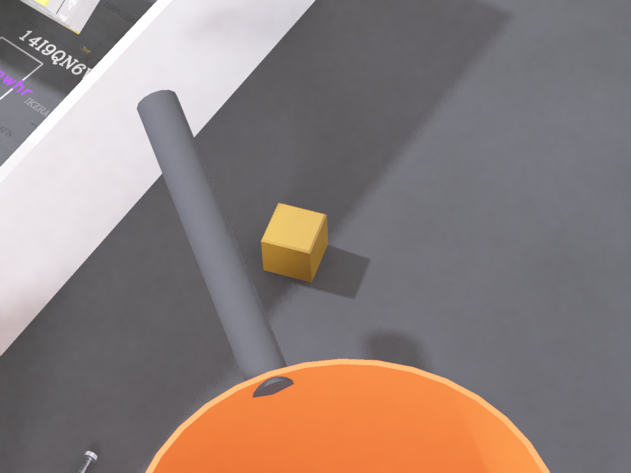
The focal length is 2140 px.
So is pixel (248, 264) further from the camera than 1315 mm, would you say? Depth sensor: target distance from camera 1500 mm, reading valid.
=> yes
